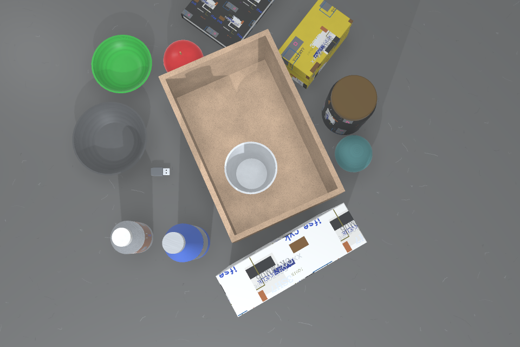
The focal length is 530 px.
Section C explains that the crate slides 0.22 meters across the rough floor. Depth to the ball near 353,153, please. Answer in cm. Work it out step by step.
Actual size ≈ 6.5 cm
Endpoints: (336, 161), (370, 145)
Size in the image = √((370 − 336)² + (161 − 145)²) = 38 px
Distance = focal length × actual size / size in the image = 530 × 6.5 / 38 = 90.7 cm
